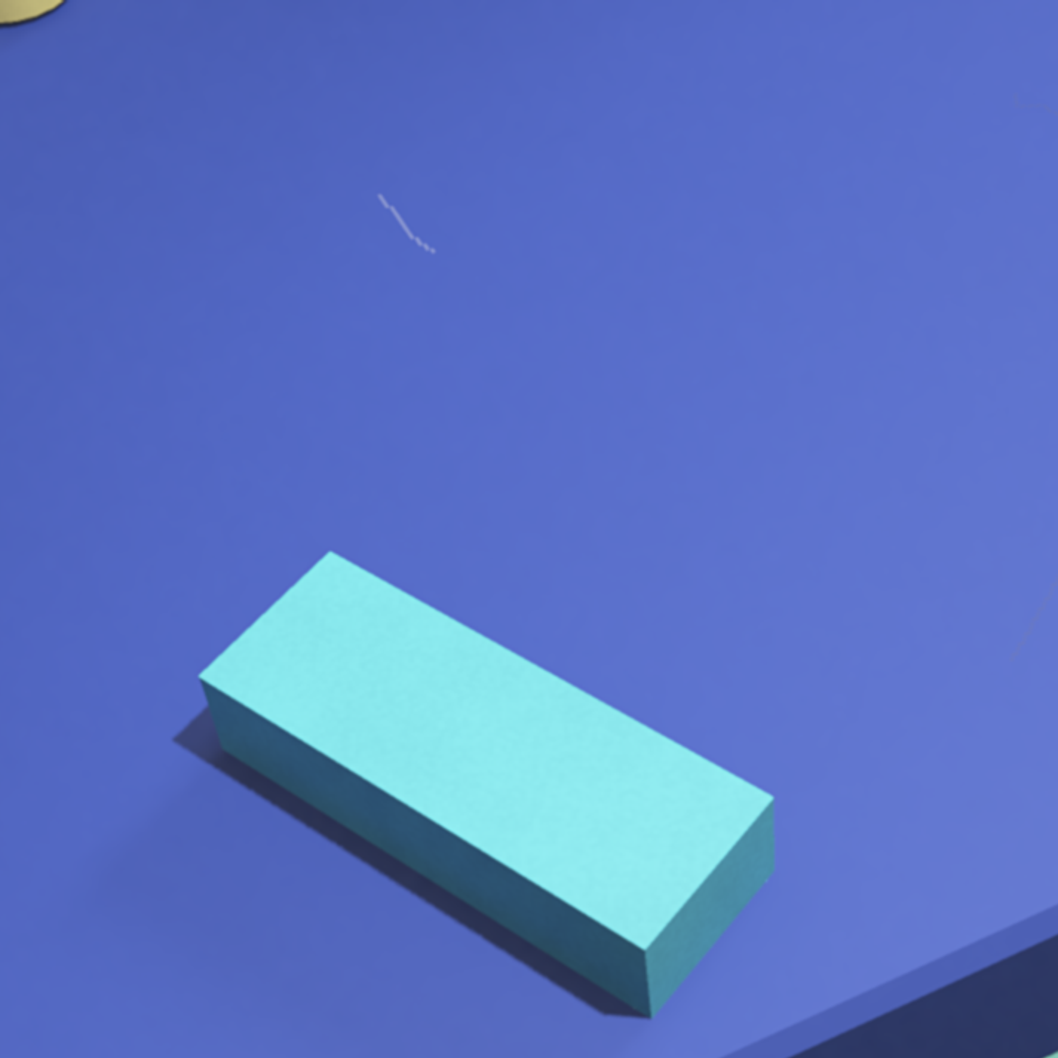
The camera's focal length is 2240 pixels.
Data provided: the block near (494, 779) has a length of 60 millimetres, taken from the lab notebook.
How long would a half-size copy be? 30 millimetres
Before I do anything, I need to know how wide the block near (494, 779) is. 24 millimetres
